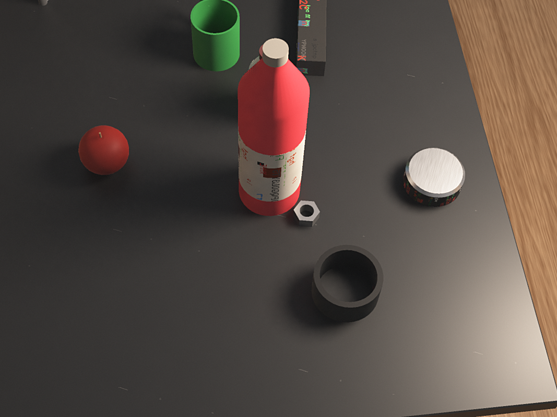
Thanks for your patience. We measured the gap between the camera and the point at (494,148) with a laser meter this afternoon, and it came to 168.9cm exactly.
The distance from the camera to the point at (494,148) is 168.9cm.
